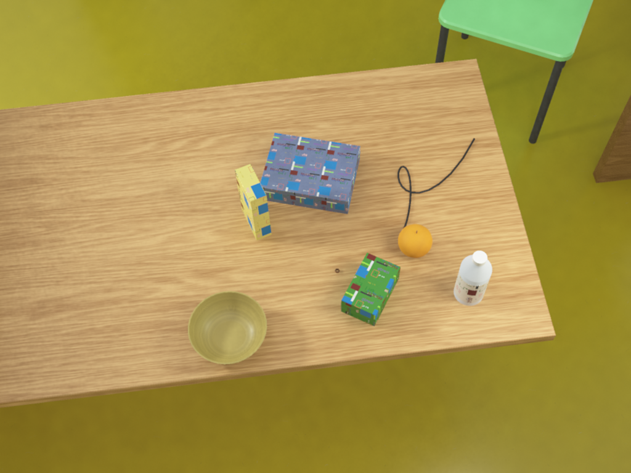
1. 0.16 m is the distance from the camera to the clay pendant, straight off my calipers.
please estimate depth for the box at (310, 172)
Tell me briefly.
1.99 m from the camera.
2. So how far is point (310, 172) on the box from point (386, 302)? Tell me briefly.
About 0.37 m, straight-line.
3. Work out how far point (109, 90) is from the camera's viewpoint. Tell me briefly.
Estimated at 3.12 m.
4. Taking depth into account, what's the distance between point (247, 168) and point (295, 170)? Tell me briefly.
About 0.17 m, straight-line.
